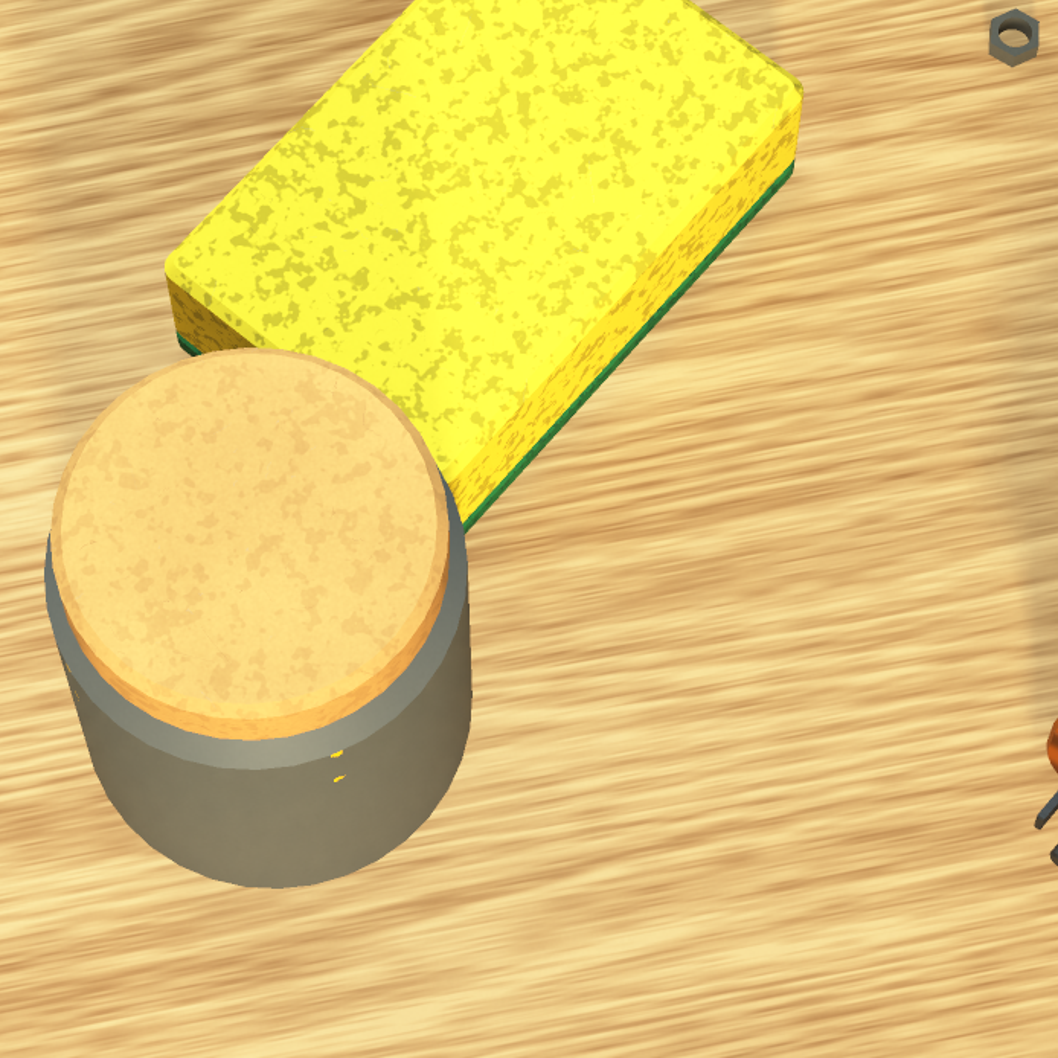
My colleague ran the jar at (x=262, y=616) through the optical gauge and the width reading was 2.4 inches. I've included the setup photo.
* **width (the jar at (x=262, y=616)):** 2.4 inches
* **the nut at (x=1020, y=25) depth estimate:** 28.6 inches
